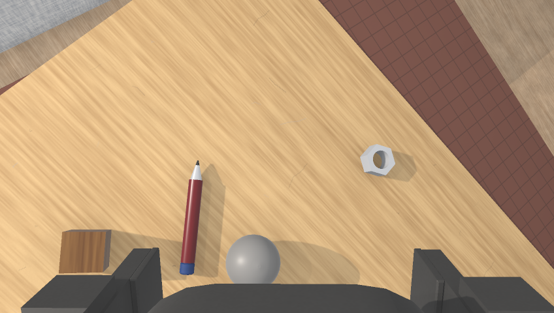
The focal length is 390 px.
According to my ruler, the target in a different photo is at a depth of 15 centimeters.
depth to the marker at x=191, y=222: 30.5 centimeters
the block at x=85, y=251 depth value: 26.8 centimeters
